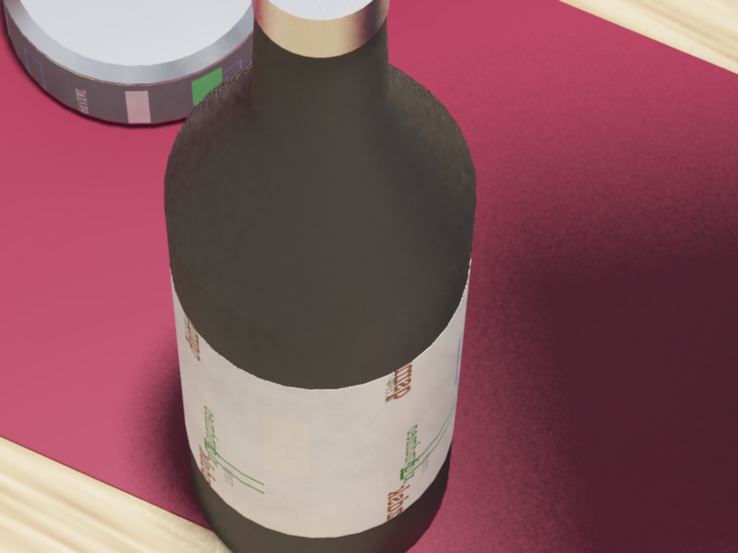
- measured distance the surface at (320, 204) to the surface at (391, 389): 3 in.
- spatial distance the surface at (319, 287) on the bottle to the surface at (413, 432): 4 in.
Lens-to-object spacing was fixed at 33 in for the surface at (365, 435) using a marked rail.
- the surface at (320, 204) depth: 29 in.
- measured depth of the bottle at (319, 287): 30 in.
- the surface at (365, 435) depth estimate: 33 in.
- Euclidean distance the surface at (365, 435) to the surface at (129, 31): 7 in.
